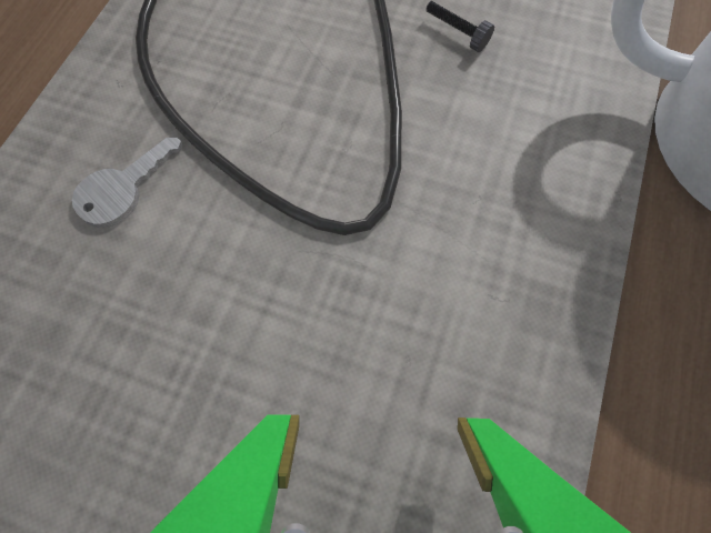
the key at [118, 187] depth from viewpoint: 190mm
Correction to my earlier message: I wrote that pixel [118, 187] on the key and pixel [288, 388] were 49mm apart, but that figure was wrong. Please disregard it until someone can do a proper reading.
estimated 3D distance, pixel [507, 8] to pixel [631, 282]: 135mm
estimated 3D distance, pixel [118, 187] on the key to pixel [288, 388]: 101mm
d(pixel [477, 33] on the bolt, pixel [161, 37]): 138mm
